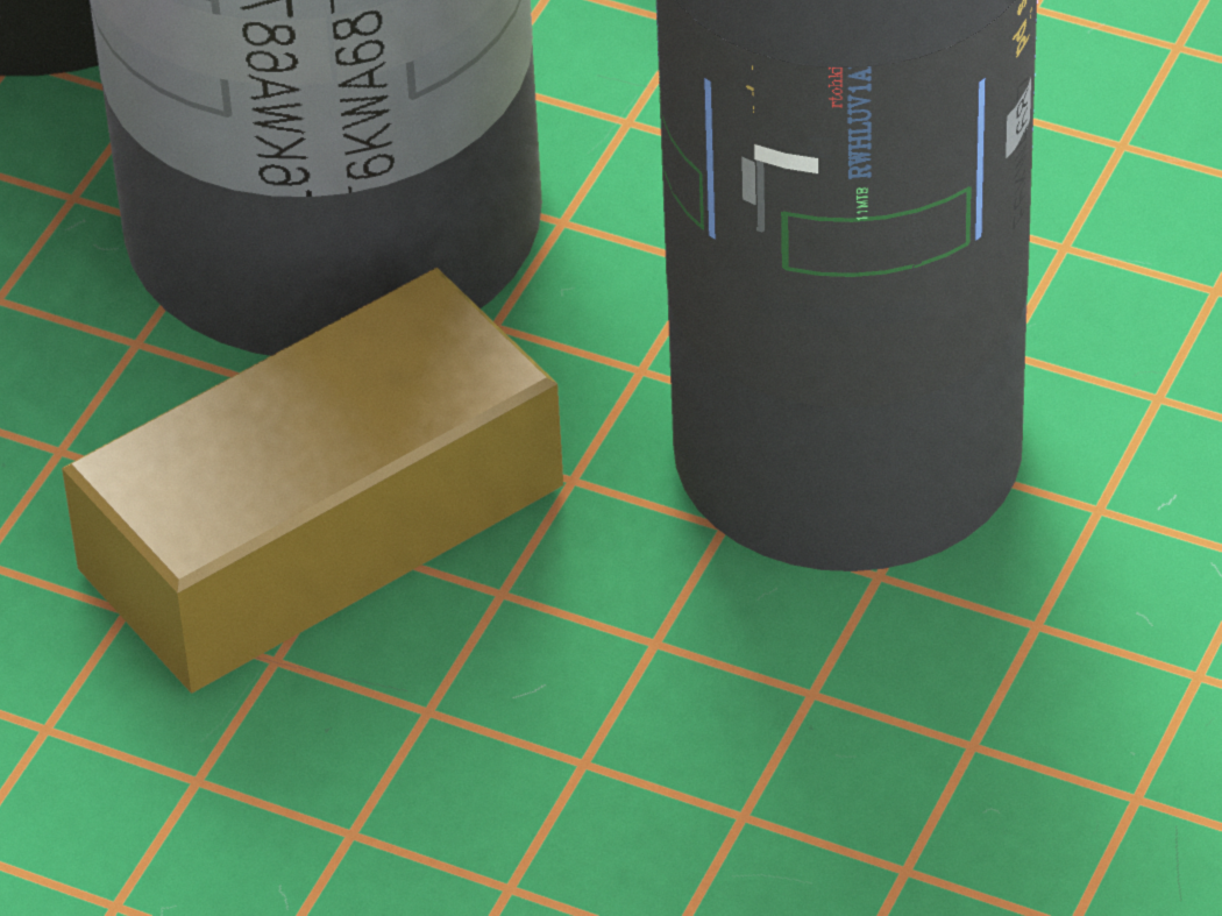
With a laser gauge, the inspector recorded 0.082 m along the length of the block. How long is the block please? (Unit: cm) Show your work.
True span ≈ 8.2 cm (as stated)
Answer: 8.2 cm
